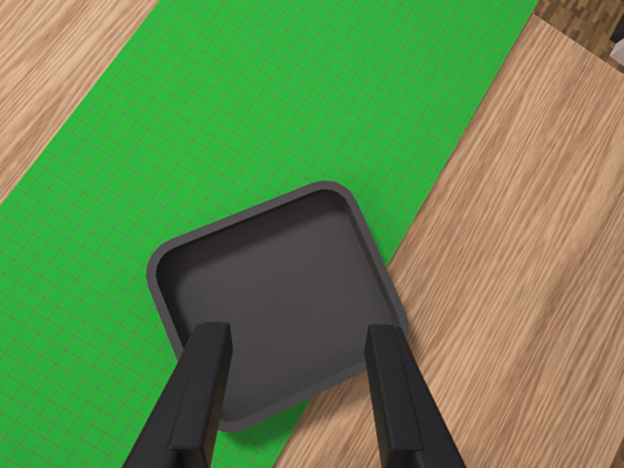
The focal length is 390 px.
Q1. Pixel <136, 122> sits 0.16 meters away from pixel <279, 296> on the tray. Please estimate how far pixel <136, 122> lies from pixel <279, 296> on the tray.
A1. 0.16 meters.

